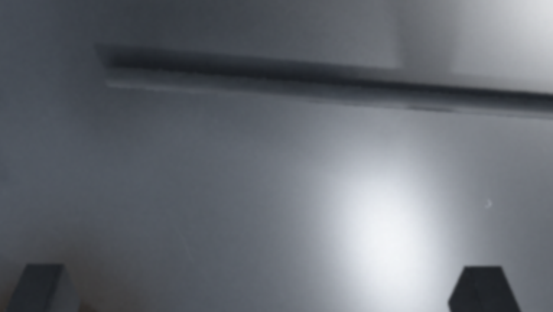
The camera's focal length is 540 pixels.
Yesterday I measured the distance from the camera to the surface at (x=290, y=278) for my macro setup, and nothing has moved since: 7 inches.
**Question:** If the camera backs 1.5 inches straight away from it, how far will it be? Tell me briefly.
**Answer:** It works out to 8.5 inches.

